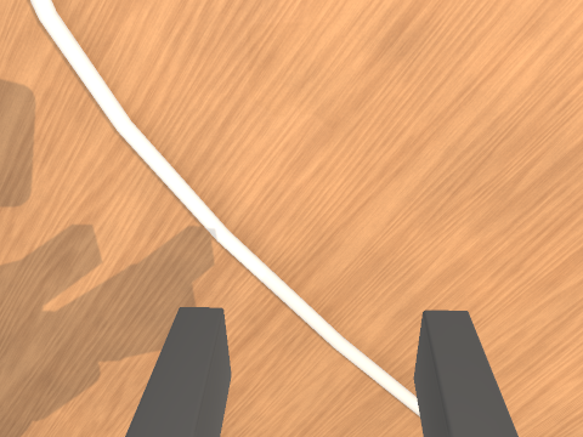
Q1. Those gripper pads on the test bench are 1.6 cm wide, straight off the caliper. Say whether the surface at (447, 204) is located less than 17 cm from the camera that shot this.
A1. no

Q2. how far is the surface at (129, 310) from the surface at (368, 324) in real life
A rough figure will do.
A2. about 11 cm

